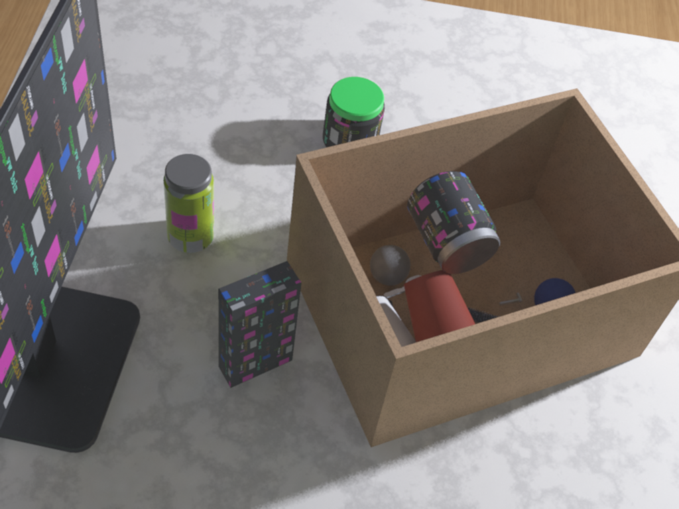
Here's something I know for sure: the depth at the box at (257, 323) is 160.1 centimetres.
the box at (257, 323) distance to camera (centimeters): 160.1
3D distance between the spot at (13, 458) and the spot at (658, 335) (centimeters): 117
